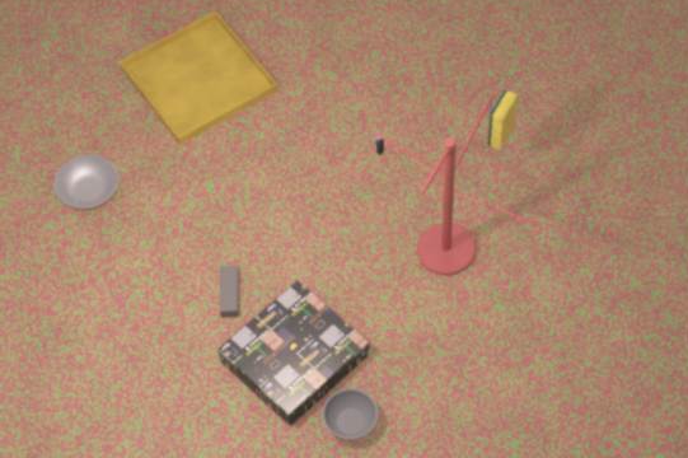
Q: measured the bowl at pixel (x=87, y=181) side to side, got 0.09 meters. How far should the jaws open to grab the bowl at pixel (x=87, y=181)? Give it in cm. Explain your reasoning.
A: True size: about 9.0 cm, as given
No estimate is needed, so the answer is 9.0 cm.
